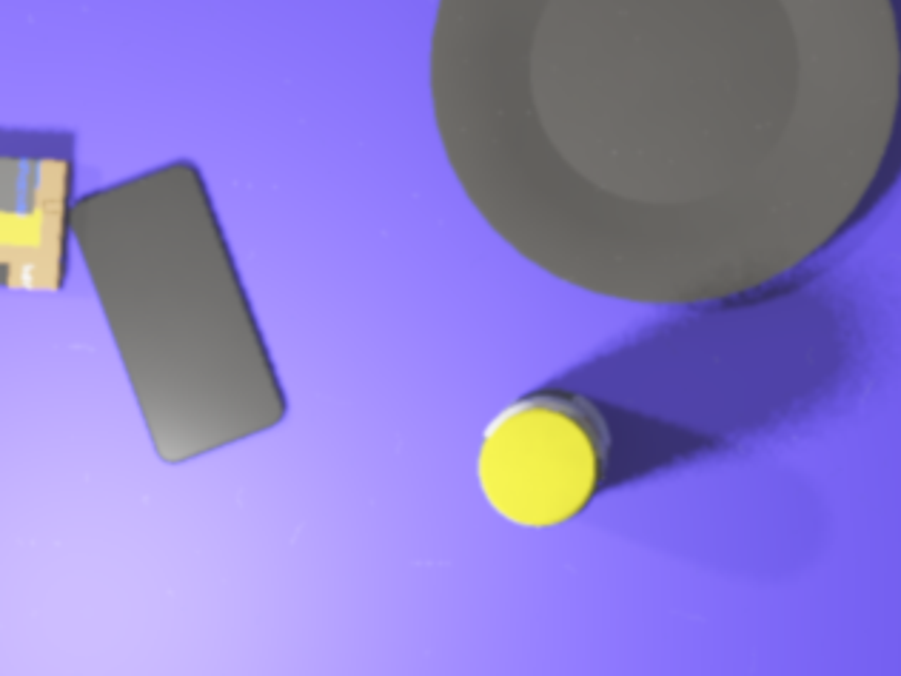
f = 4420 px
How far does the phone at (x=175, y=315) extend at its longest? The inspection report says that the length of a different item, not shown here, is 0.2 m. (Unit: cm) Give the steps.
Distance from the camera ≈ 244.2 cm
Edges: (127, 182), (225, 444)
Apparent size = sqrt((225 - 127)^2 + (444 - 182)^2) = 280 px
True size = distance from the camera * apparent size / focal length = 244.2 * 280 / 4420 = 15.5 cm
